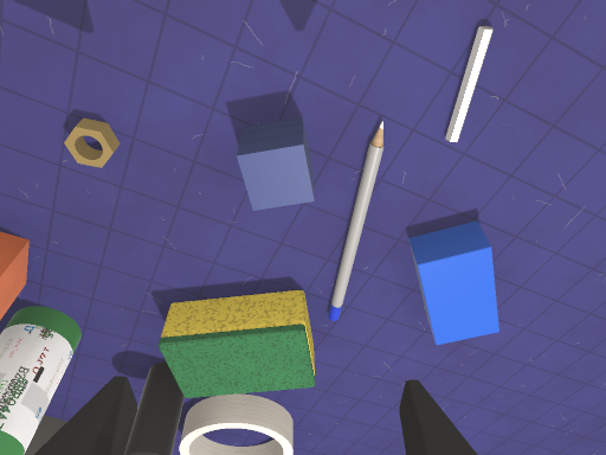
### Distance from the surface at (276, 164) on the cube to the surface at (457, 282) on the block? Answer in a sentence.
Between the surface at (457, 282) on the block and the surface at (276, 164) on the cube, the distance is 4.9 inches.

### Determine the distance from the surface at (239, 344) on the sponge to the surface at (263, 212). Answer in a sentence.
Measured in 3D, the distance from the surface at (239, 344) on the sponge to the surface at (263, 212) is 3.1 inches.

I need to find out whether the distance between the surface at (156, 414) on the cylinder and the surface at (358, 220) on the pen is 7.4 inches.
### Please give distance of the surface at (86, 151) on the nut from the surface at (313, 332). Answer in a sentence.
A string stretched from the surface at (86, 151) on the nut to the surface at (313, 332) would measure 7.1 inches.

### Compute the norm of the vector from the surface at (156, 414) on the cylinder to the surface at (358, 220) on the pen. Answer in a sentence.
The distance from the surface at (156, 414) on the cylinder to the surface at (358, 220) on the pen is 7.3 inches.

